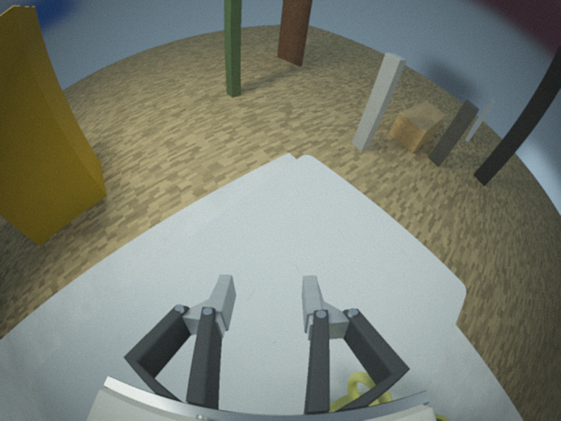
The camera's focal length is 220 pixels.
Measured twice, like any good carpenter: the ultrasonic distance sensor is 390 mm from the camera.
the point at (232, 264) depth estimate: 235 mm.
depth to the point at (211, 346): 76 mm.
